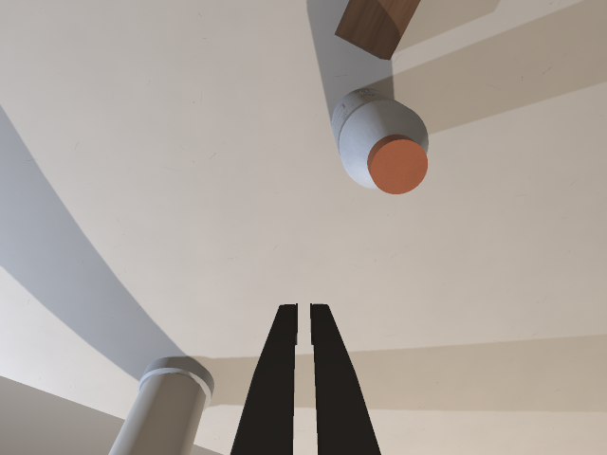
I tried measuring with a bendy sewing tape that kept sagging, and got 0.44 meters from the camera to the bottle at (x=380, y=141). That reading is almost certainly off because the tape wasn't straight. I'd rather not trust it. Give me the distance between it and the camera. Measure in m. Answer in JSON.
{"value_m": 0.191}
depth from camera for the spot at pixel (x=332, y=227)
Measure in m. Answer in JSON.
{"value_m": 0.355}
